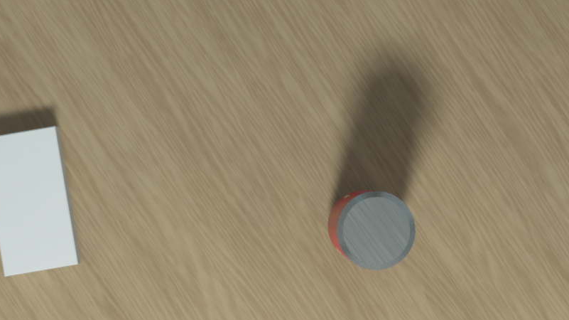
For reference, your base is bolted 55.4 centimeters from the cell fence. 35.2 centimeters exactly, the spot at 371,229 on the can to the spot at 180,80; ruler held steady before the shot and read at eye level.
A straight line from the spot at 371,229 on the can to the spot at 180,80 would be 35.2 centimeters long.
